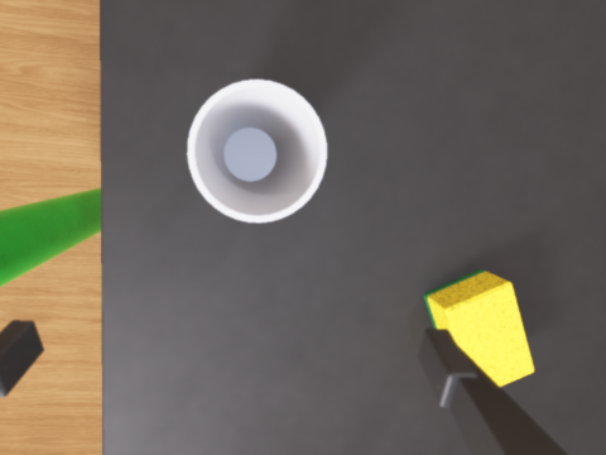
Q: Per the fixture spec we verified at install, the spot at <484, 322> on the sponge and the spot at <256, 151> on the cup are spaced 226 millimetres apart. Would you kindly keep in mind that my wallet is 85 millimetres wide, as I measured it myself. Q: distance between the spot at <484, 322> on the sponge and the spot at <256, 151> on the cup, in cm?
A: 22.6 cm.
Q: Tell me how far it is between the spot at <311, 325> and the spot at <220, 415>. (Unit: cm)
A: Approx. 11.6 cm.
